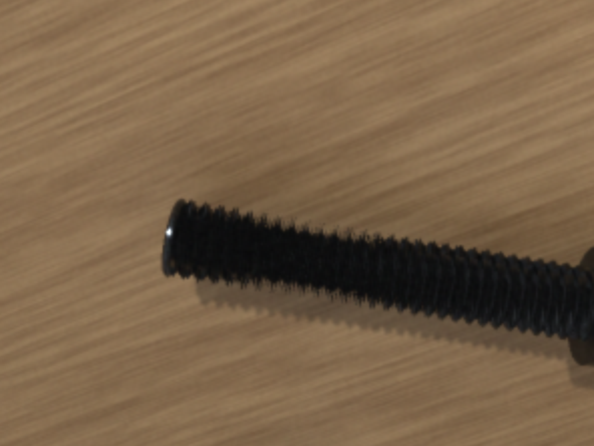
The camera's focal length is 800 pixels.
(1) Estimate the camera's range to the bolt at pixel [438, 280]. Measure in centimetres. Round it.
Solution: 19
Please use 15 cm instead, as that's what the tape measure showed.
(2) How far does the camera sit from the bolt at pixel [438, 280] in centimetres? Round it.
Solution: 15
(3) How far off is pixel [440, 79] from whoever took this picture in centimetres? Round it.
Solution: 15
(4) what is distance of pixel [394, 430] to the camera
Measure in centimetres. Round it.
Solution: 20
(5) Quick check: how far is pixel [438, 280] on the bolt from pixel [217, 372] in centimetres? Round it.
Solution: 6
